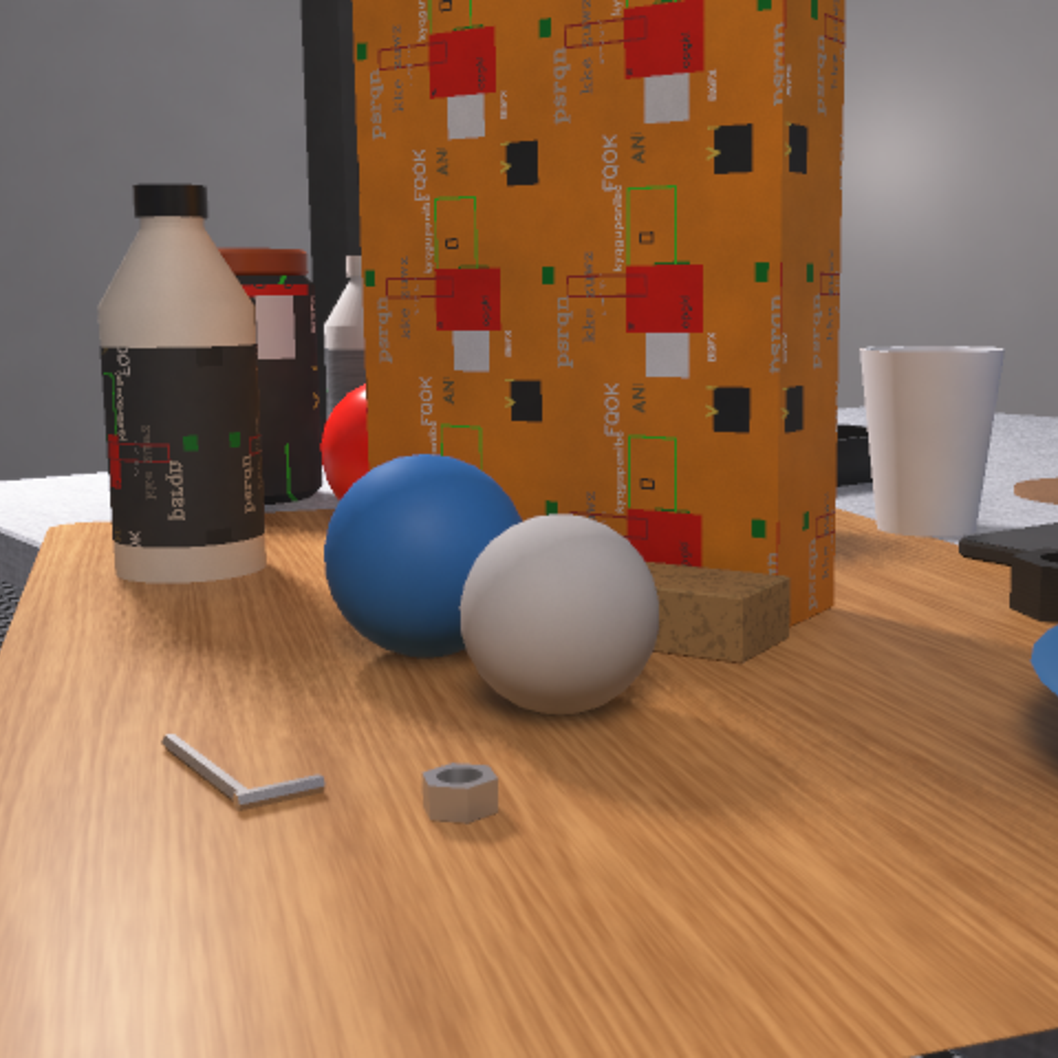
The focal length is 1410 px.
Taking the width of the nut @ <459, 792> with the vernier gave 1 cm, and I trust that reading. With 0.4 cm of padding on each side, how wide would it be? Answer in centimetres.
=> 1.8 cm
